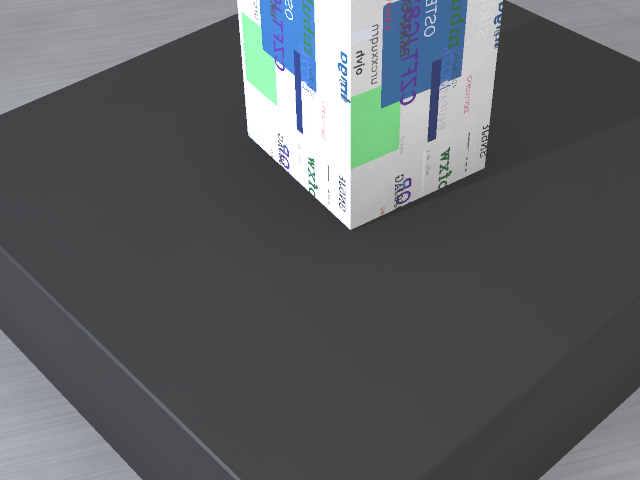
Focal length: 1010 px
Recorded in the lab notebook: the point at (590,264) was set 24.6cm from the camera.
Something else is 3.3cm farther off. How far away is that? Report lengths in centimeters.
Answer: 27.9
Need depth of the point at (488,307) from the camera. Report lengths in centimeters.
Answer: 23.6
